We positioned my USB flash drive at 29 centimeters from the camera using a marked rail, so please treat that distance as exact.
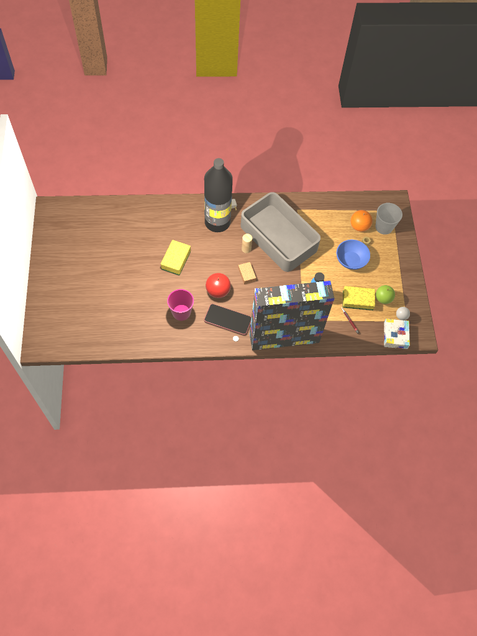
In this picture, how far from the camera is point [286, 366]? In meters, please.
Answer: approximately 2.82 metres
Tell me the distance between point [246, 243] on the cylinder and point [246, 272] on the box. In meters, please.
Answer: approximately 0.1 metres
